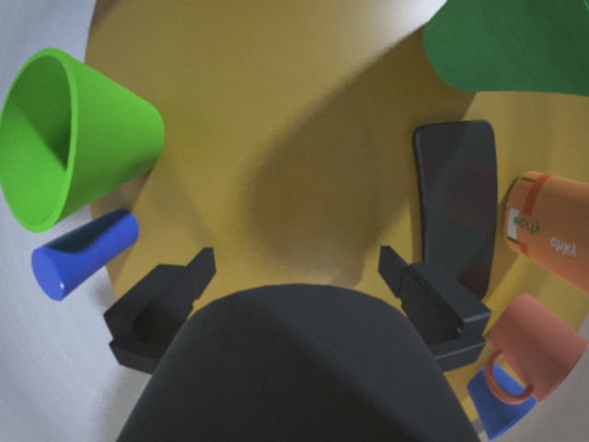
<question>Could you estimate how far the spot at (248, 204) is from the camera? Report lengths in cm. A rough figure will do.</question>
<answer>13</answer>
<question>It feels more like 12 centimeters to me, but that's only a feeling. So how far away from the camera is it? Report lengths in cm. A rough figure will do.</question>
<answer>13</answer>
